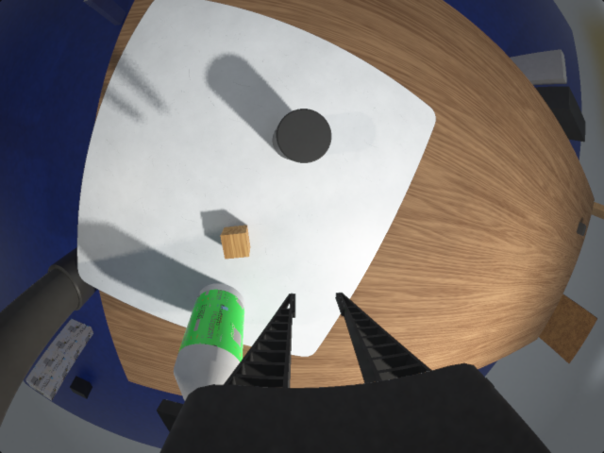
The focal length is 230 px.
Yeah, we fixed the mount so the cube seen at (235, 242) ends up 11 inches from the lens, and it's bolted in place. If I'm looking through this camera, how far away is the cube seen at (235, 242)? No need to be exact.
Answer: 11 inches
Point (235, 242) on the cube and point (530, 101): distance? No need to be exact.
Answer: 29 inches
